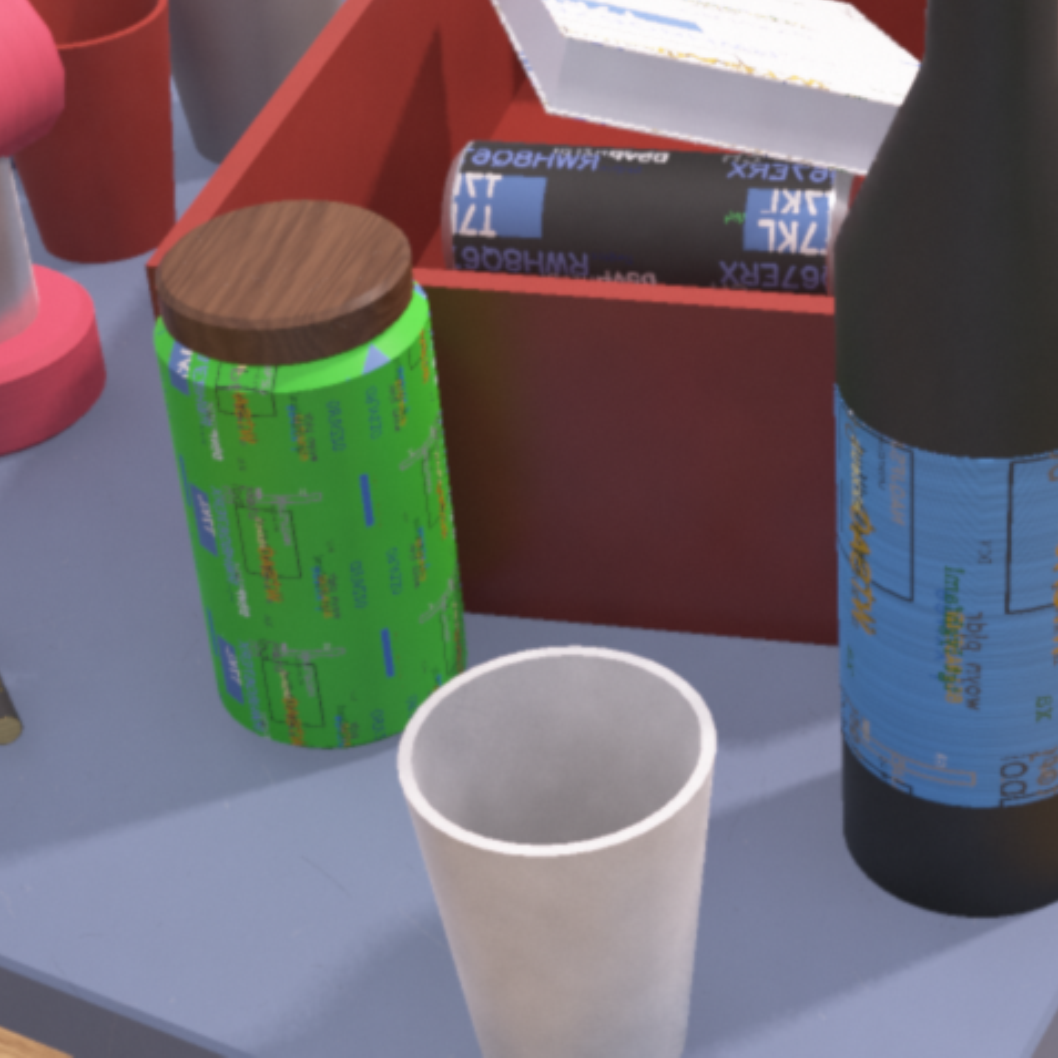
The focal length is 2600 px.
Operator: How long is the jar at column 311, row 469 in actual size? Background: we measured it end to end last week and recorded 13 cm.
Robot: 13 cm
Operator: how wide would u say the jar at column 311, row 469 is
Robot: 5.9 cm
